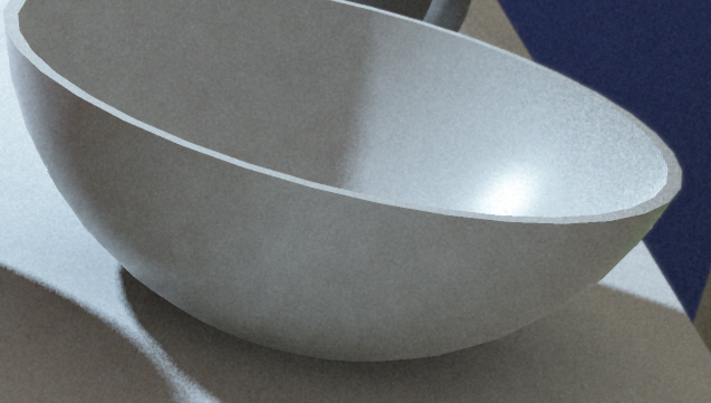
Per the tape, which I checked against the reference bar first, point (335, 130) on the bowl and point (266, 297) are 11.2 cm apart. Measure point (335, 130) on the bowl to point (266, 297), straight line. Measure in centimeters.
I get 11.2 cm.

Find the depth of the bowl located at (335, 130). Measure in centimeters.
The depth is 50.7 cm.

